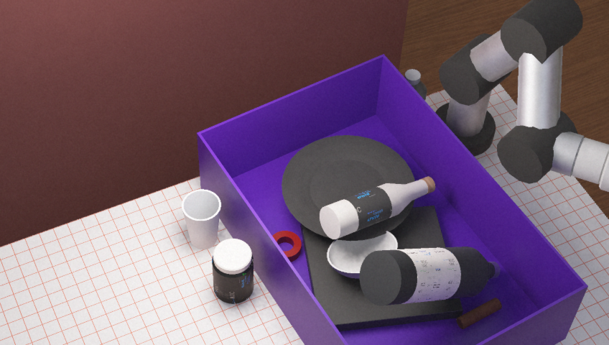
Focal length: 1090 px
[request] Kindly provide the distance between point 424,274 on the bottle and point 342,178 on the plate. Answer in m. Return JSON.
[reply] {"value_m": 0.34}
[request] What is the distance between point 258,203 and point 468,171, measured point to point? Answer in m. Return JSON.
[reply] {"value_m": 0.4}
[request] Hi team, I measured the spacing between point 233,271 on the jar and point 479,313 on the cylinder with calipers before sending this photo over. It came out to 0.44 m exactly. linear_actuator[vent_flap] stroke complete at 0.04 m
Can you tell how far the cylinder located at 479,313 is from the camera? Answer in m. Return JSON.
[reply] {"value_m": 1.92}
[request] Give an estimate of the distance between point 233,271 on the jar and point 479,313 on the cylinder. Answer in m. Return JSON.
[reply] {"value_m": 0.44}
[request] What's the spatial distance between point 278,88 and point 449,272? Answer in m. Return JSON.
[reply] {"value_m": 0.92}
